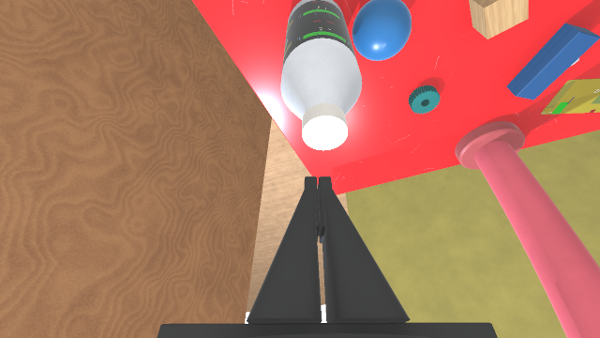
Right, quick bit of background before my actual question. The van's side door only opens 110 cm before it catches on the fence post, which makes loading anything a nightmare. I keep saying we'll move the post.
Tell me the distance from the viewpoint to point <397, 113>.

36.1 cm

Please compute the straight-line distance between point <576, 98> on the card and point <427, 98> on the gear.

21 cm

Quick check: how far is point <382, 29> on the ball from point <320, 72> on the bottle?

10.3 cm

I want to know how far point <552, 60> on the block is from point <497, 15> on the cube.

10.6 cm

